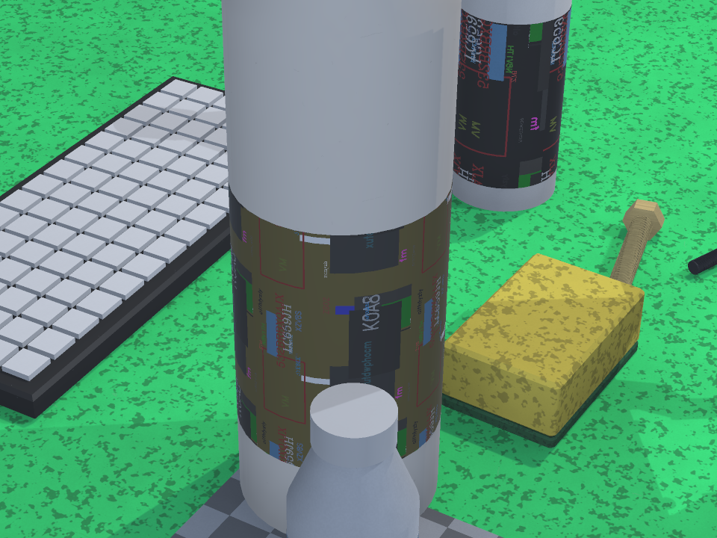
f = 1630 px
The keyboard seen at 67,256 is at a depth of 84.2cm.
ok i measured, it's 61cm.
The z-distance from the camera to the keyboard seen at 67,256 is 61cm.
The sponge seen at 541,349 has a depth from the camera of 54.1cm.
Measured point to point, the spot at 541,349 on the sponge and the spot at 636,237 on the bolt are 10.6cm apart.
